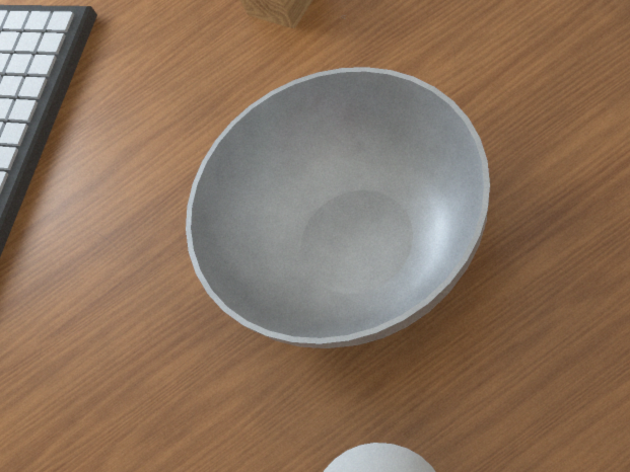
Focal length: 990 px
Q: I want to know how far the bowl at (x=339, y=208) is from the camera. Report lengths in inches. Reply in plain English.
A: Depth: 23.1 in.
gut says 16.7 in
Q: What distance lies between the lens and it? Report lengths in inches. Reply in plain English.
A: It's roughly 23.1 in from the lens.
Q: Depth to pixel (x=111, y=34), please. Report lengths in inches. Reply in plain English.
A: I'd estimate 28 in.
